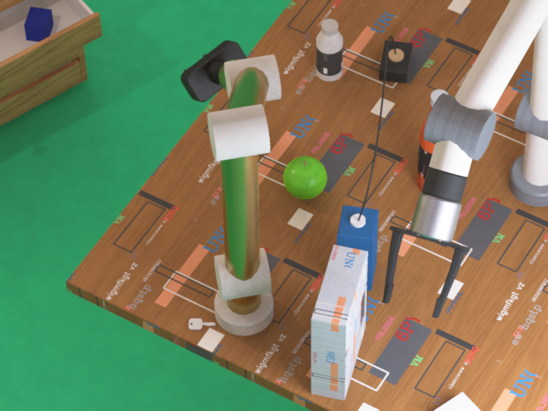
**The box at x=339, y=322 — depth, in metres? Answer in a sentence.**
The camera sees the box at x=339, y=322 at a depth of 3.44 m.

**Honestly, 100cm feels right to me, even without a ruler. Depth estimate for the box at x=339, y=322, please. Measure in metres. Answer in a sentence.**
Relative to the camera, the box at x=339, y=322 sits at a depth of 3.44 m.

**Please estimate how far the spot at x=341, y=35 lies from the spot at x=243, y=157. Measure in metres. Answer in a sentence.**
The Euclidean distance from the spot at x=341, y=35 to the spot at x=243, y=157 measures 0.83 m.

